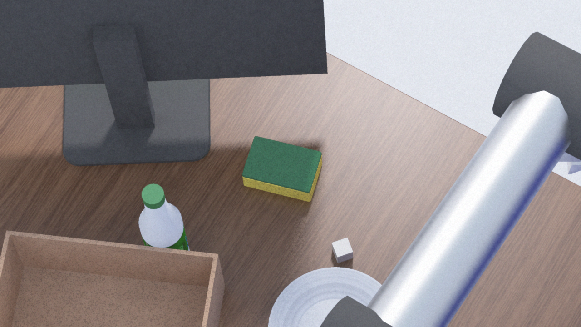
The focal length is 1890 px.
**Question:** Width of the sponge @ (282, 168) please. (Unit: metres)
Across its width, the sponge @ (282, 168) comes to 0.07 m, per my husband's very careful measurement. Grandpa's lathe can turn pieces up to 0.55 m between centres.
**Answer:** 0.07 m

